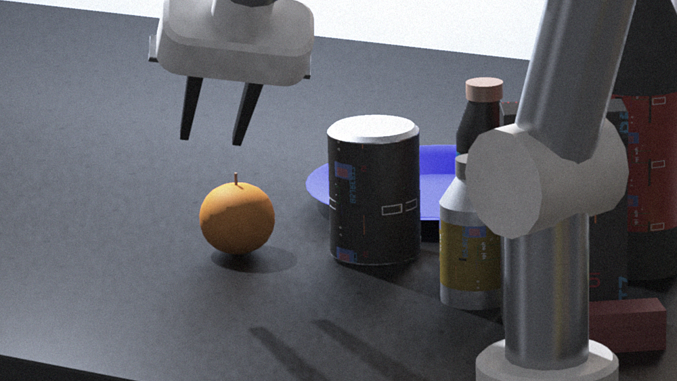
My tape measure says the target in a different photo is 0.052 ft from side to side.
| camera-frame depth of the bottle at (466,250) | 7 ft |
